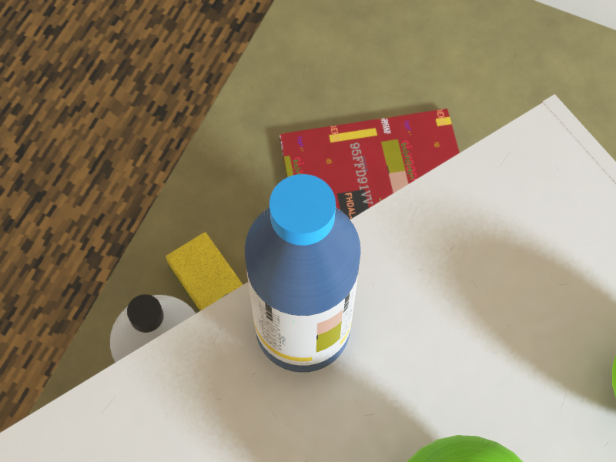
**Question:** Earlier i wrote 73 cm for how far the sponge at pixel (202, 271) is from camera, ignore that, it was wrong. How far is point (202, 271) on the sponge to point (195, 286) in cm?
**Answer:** Just about 2.1 cm.

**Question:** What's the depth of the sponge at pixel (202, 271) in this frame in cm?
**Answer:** Approximately 115.9 cm.

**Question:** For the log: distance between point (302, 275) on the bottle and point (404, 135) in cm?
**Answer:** roughly 81.7 cm

